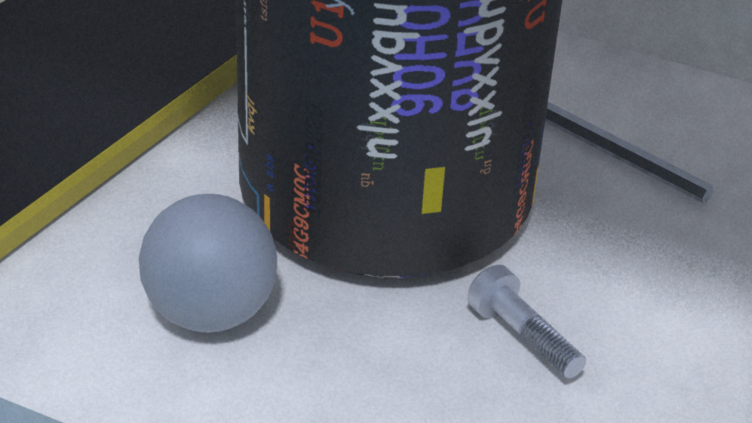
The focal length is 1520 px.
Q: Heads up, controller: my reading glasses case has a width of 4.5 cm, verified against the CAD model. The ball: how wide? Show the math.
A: Distance ≈ 31.3 cm
Endpoints: (139, 263), (277, 263)
Size in pixels = 277 - 139 = 138 px
Actual size = distance × size in pixels / focal length = 31.3 × 138 / 1520 = 2.8 cm
